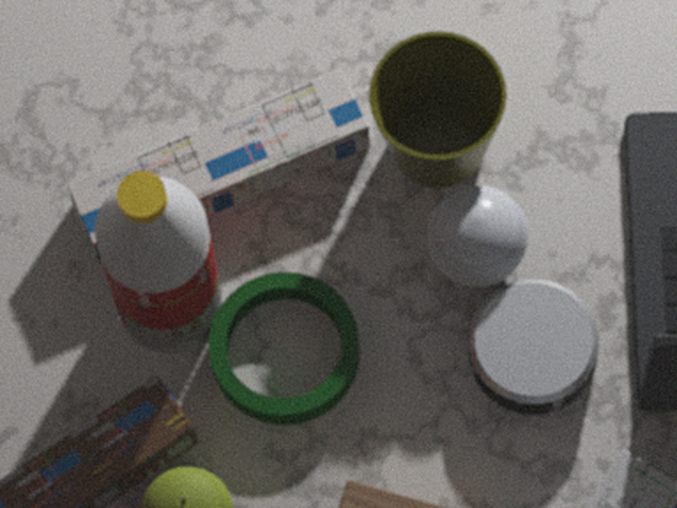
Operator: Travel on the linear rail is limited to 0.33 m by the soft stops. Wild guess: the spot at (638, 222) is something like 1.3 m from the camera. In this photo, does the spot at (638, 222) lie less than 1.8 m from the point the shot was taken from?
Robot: no
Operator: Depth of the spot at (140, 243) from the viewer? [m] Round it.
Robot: 2
